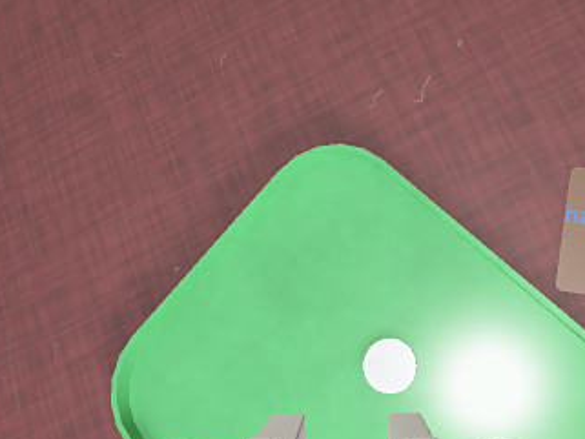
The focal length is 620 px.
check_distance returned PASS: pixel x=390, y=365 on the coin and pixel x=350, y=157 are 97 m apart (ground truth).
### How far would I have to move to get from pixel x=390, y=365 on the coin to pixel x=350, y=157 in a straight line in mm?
Roughly 97 millimeters. The 97 m figure must have the wrong number or unit.

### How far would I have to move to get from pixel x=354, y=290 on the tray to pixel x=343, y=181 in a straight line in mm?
It comes to 51 millimeters.

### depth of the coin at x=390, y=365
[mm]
255 millimeters.

